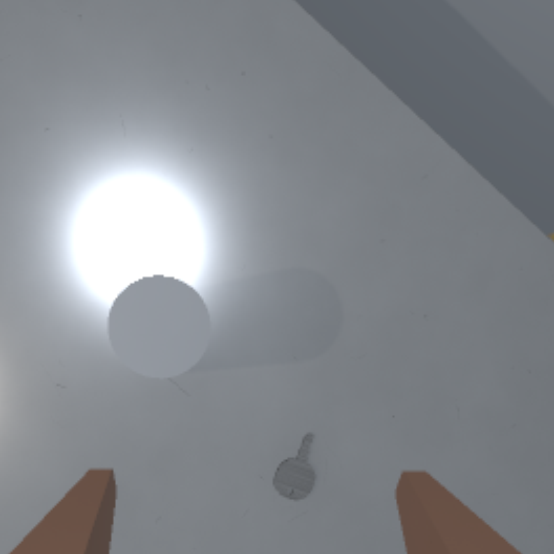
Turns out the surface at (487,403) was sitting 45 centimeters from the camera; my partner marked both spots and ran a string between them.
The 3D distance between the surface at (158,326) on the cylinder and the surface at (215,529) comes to 18.7 centimeters.
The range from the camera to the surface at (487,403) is 45 centimeters.
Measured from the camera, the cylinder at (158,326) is 30.4 centimeters away.
